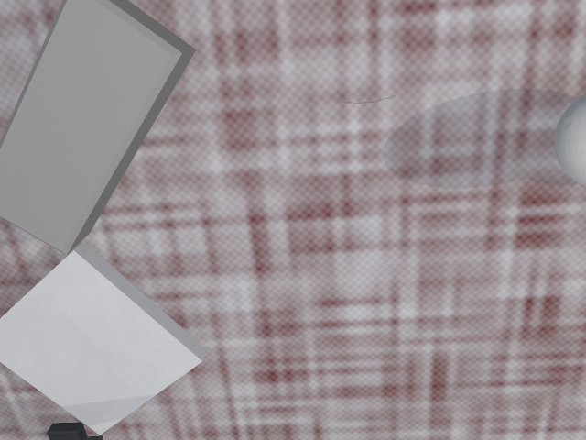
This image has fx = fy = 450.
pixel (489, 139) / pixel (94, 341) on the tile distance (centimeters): 14
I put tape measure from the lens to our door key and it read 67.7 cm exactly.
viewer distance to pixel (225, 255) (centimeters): 14.4
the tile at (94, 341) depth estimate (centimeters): 15.1
